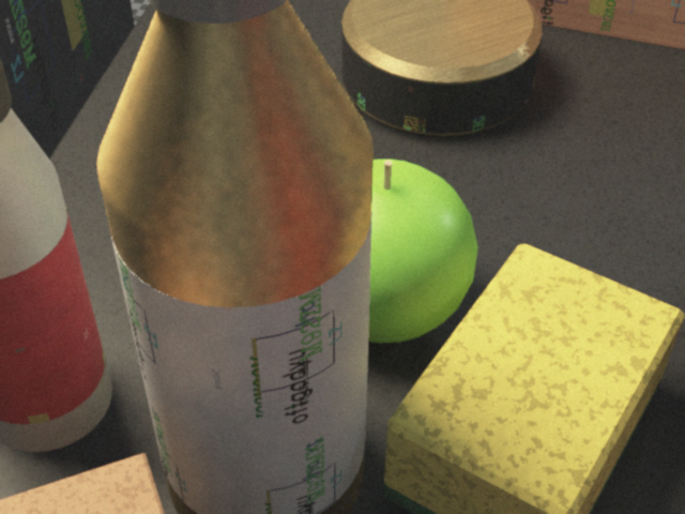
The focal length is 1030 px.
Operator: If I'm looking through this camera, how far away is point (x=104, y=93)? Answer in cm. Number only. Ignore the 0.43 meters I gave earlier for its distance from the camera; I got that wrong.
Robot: 45.5
